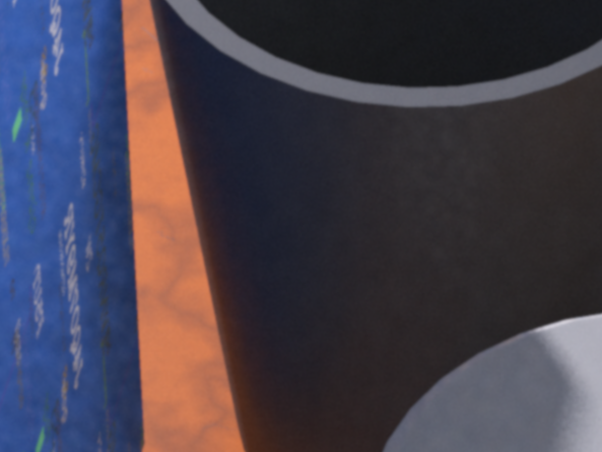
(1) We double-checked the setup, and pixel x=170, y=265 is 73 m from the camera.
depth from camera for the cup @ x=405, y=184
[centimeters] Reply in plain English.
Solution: I'd estimate 64 cm.
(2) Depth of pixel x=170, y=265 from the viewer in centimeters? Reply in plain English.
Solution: About 73 cm, going by the photo. Is 73 m a typo?
